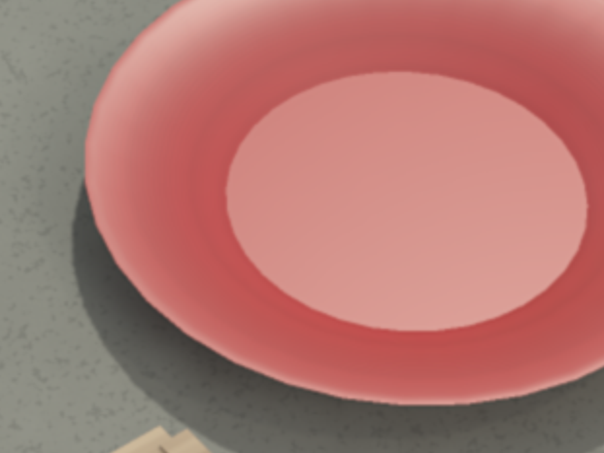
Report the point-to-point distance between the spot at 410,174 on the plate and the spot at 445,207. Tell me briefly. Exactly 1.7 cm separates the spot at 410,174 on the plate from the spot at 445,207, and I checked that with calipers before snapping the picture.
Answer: It's 1.7 cm, as stated.
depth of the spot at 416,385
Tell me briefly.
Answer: That's 105.3 cm.
